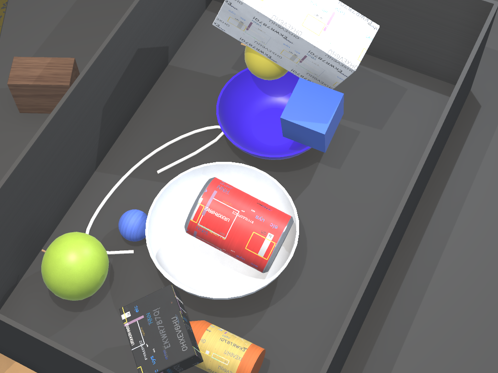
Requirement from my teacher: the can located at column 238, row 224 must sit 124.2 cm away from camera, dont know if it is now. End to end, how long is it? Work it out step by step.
Distance: about 95.5 cm
Opposite edges: (194, 202), (280, 246)
Size in pixels = sqrt((280 - 194)^2 + (246 - 202)^2) = 97 px
Focal length: about 850 px
Physical size = distance * size in pixels / focal length = 95.5 * 97 / 850 = 10.9 cm
